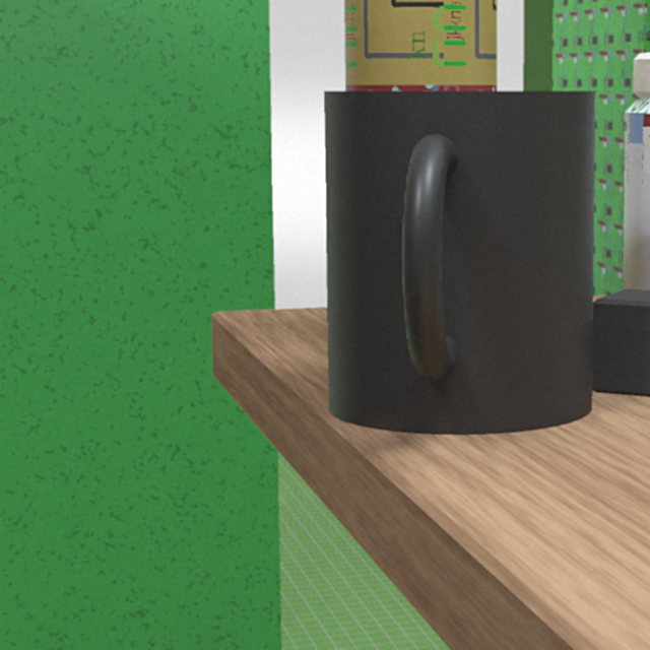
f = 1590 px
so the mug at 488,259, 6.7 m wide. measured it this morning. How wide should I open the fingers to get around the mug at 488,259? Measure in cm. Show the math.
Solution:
6.7 m can't be right, so I'll go by the picture.
Distance ~ 45.5 cm
Endpoints: (326, 262), (593, 262)
Size in pixels = 593 - 326 = 267 px
True size = distance * size in pixels / focal length = 45.5 * 267 / 1590 = 7.6 cm
